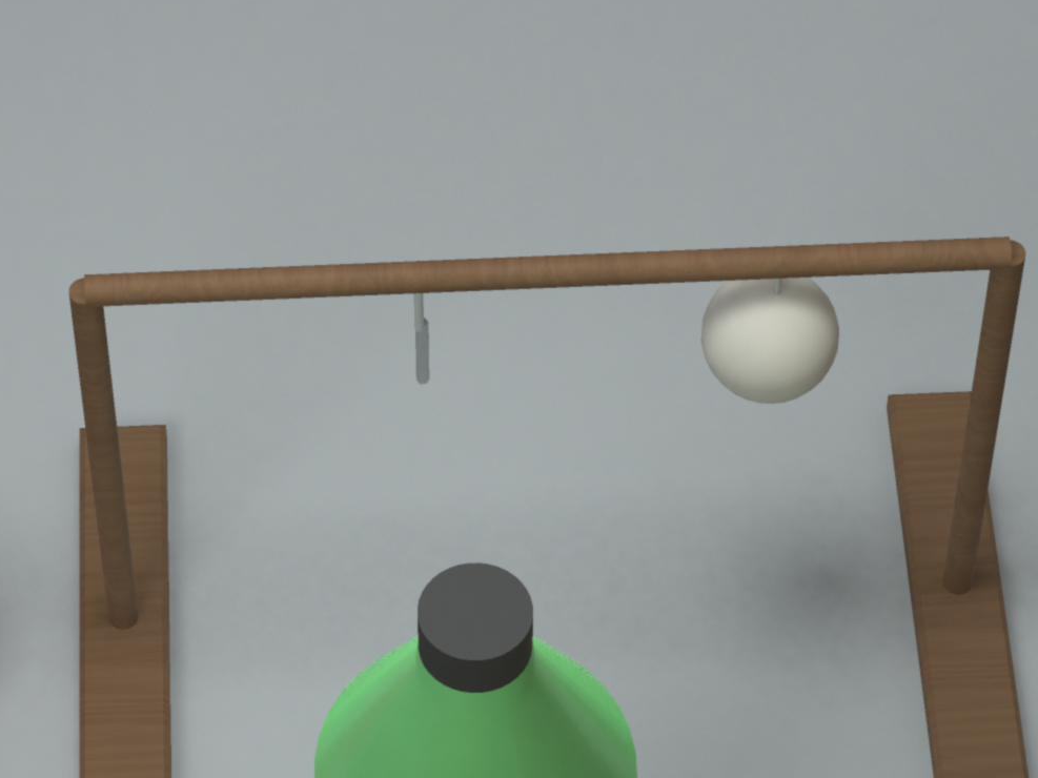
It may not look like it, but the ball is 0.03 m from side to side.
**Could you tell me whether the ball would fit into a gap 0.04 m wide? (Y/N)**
Y

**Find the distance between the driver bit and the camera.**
~1.01 m

